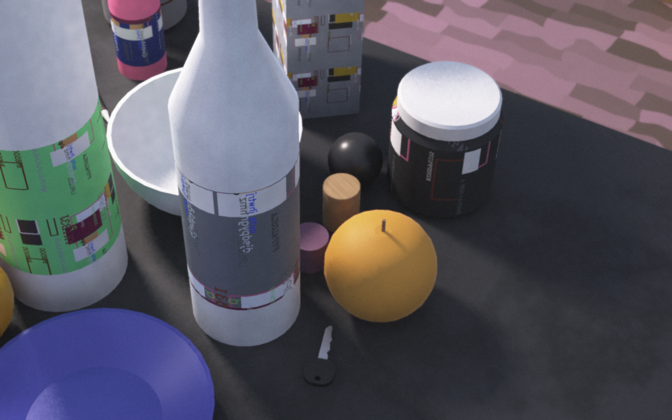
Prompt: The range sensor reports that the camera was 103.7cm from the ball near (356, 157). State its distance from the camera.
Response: 103.7cm.

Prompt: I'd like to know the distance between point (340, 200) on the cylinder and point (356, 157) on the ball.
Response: 5.7cm.

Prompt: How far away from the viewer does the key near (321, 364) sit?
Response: 92.4cm.

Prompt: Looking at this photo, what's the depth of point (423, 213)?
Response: 104.2cm.

